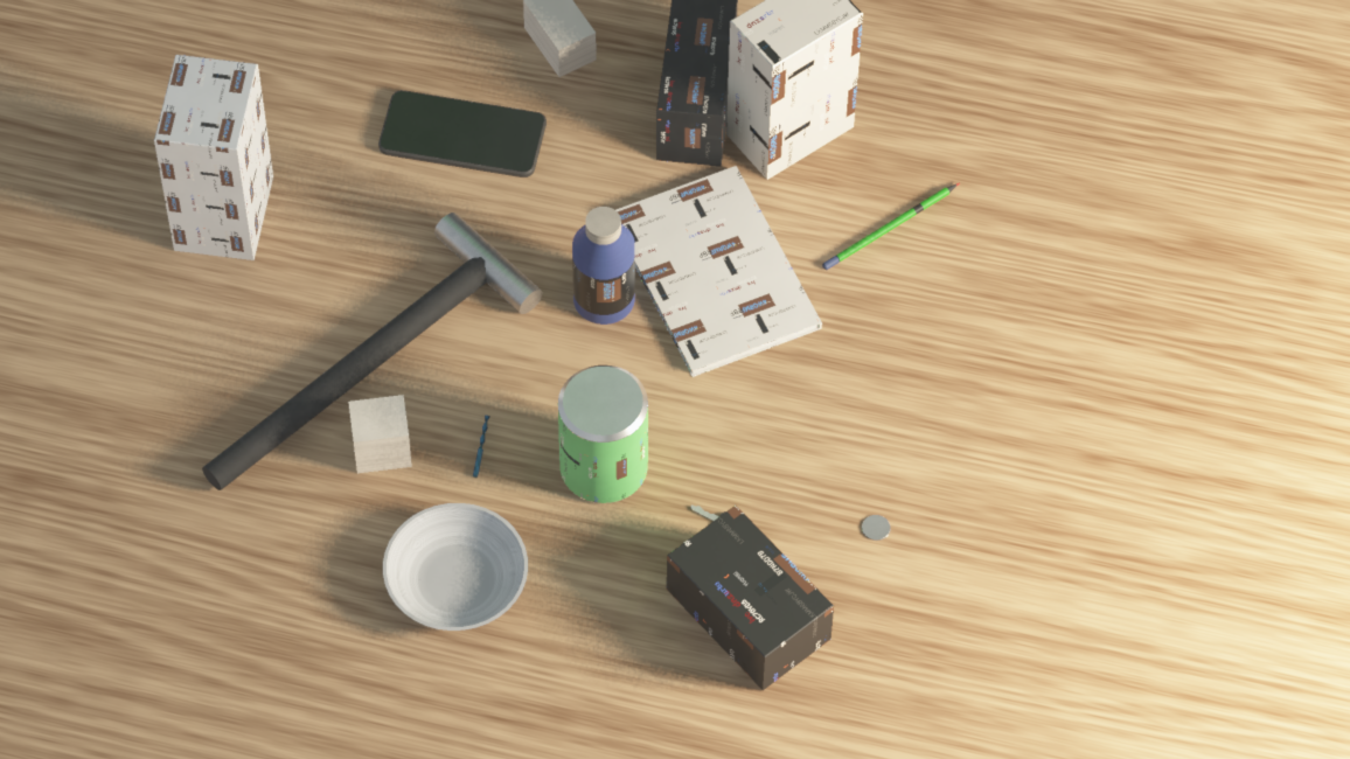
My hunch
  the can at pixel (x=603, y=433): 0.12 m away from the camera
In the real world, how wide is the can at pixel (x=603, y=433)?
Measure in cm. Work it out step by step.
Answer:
Distance: about 327.1 cm
Opposite edges: (559, 433), (647, 433)
Apparent span = 647 - 559 = 88 px
Focal length: about 3990 px
Actual span = distance * apparent span / focal length = 327.1 * 88 / 3990 = 7.2 cm
